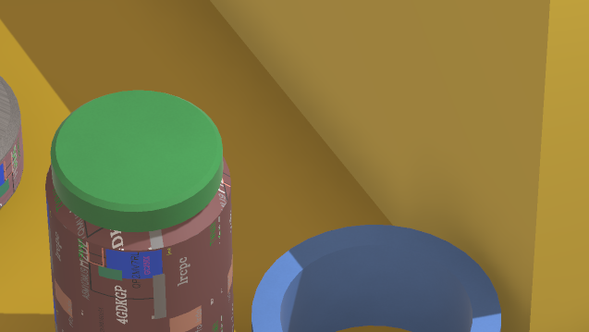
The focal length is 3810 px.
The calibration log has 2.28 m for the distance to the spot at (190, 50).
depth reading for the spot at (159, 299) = 1.98 m
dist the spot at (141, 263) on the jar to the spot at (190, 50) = 0.34 m
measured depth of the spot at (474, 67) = 1.99 m
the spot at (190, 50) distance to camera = 2.28 m
